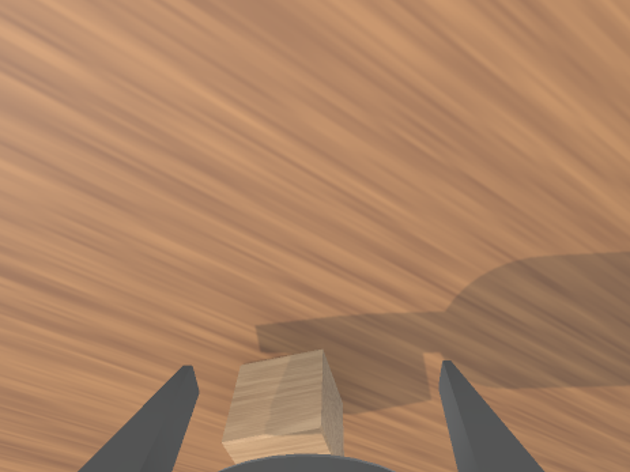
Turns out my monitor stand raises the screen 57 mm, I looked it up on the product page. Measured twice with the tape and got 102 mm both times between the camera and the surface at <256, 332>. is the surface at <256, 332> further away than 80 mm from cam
Yes.
